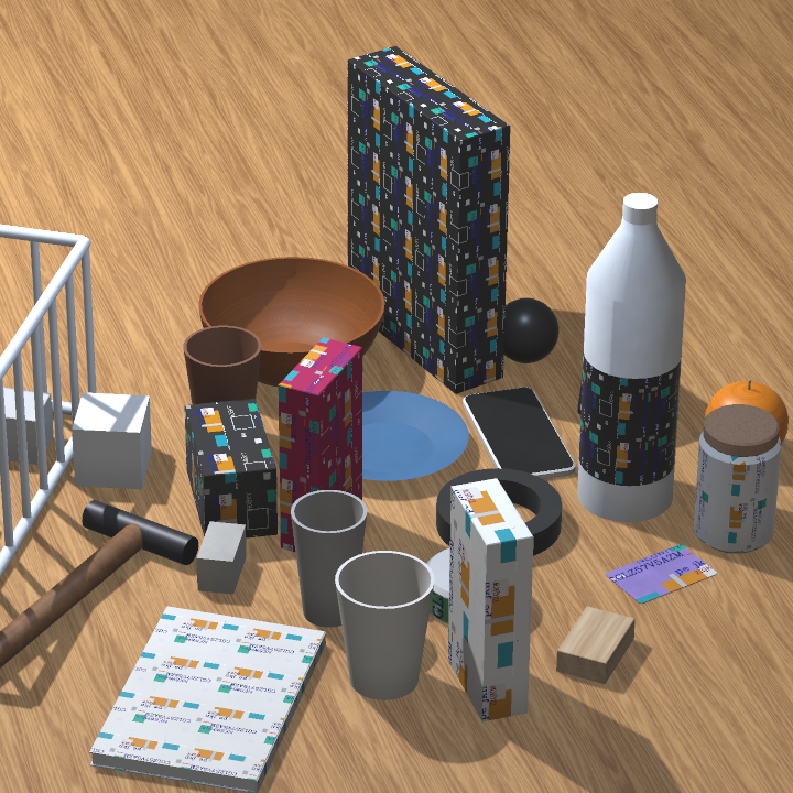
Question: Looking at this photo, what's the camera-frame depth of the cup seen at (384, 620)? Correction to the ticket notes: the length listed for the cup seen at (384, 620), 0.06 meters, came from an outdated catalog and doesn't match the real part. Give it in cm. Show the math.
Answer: Real size ≈ 12.5 cm
Edge pixels: (366, 696), (389, 551)
Size in the image = √((389 - 366)² + (696 - 551)²) = 147 px
Focal length ≈ 3390 px
Distance from the camera = focal length × real size / size in the image = 3390 × 12.5 / 147 = 288.3 cm
